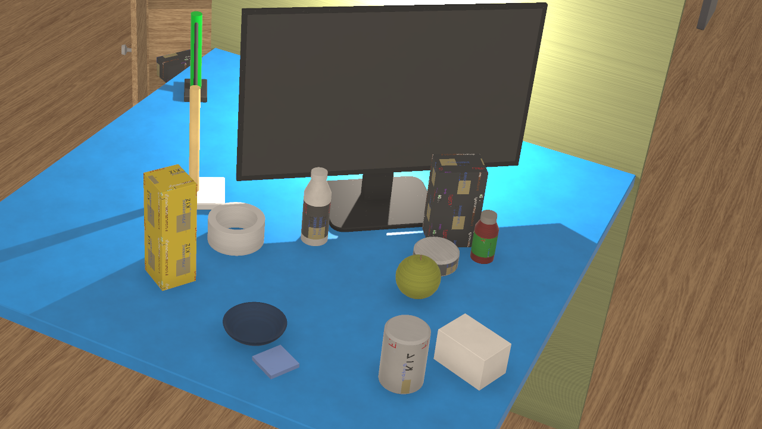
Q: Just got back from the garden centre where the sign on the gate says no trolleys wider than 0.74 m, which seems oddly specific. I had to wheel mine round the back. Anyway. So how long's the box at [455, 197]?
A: The true length of the box at [455, 197], not its pixel size, is 0.17 m.
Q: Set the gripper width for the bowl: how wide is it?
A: The width of the bowl is 0.11 m.
